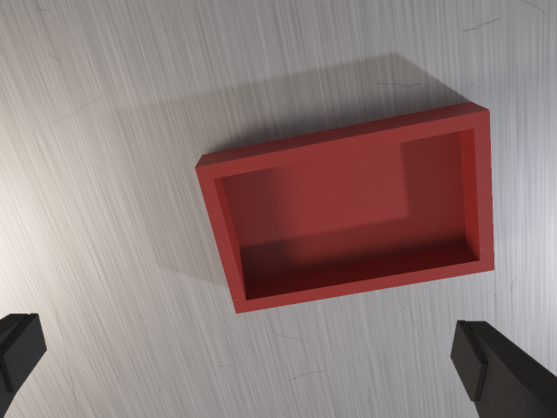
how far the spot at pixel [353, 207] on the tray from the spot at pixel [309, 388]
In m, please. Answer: 0.134 m
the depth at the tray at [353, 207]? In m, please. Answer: 0.261 m
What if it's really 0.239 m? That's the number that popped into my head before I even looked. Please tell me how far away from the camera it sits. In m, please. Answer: 0.261 m
